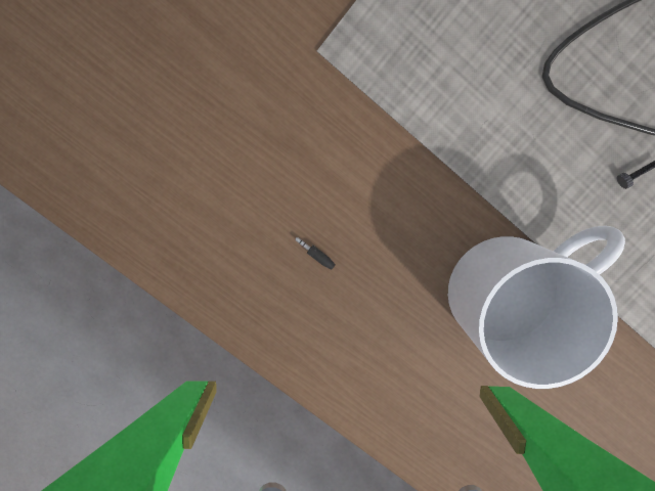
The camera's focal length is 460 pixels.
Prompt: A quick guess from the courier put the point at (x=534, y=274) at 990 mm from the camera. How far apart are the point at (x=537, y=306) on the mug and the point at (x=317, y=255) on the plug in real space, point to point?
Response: about 182 mm

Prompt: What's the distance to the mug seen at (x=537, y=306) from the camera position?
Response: about 369 mm

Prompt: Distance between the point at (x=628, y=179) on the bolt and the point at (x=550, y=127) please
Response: about 70 mm

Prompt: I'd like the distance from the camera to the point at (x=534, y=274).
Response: about 364 mm

